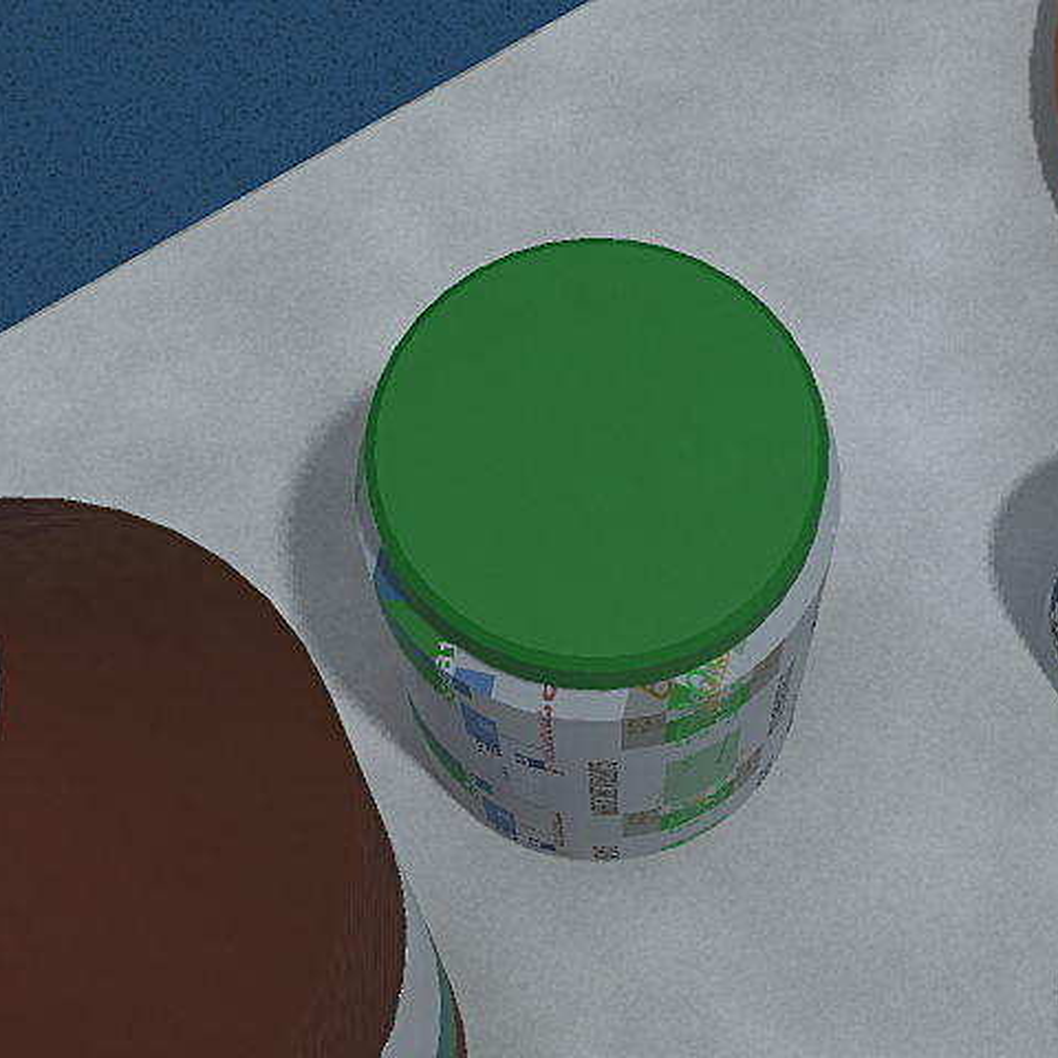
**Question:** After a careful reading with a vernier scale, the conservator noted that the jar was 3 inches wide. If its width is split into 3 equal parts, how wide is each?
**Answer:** 1 inch

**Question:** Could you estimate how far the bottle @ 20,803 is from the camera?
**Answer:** 9 inches

